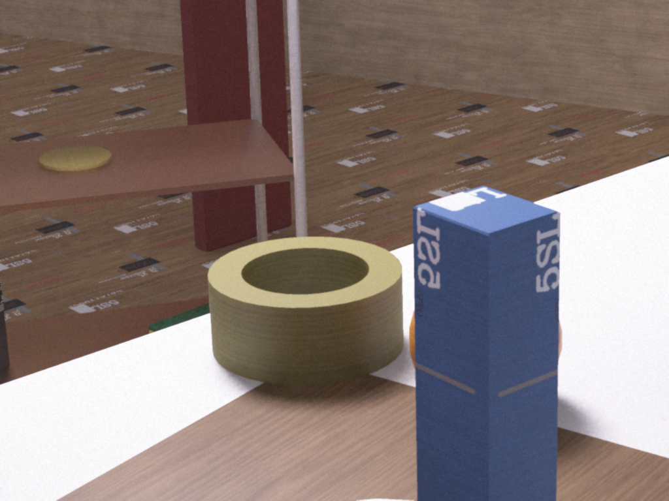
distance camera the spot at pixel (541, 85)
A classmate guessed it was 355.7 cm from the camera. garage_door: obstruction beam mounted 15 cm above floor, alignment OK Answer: 403.3 cm
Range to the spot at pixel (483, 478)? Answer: 73.7 cm
